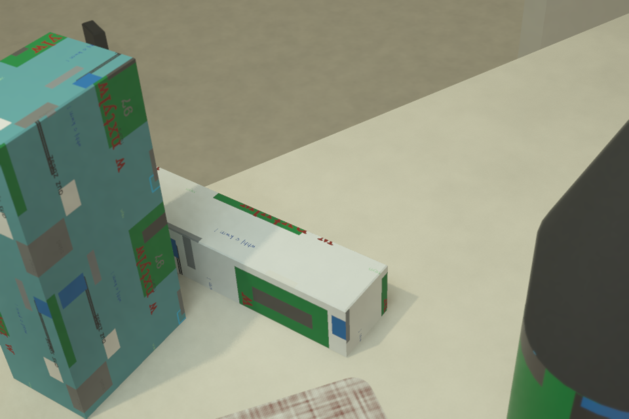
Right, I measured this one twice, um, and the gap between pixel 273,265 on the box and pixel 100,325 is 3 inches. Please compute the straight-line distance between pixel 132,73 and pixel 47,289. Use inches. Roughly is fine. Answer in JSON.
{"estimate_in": 3}
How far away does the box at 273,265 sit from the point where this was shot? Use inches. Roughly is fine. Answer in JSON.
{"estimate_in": 14}
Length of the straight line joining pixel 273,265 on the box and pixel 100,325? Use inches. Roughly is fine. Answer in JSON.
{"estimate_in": 3}
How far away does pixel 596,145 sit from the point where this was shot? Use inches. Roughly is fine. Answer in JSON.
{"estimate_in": 18}
